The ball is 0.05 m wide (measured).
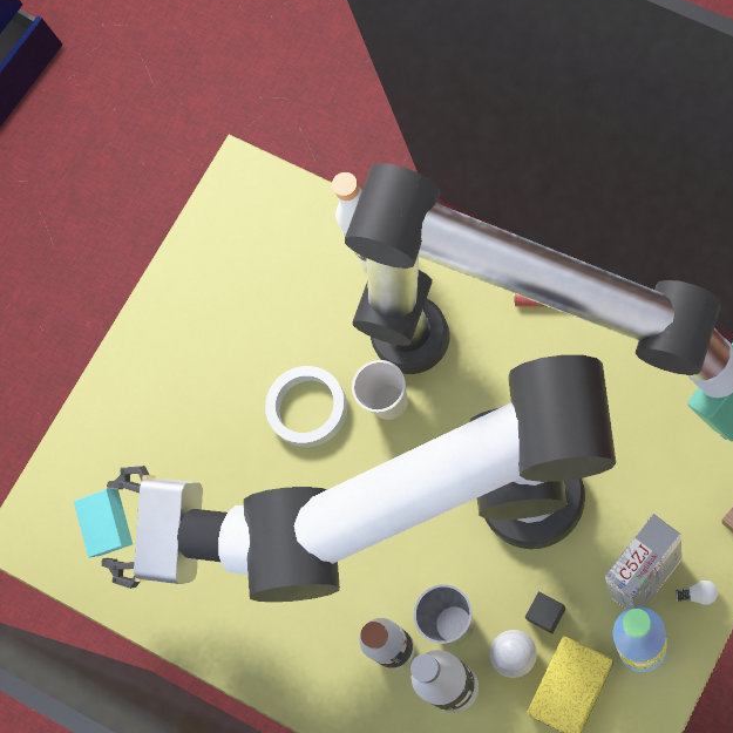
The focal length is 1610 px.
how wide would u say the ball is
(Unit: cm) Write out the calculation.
Actual size ≈ 5.0 cm (from the question)
Answer: 5.0 cm
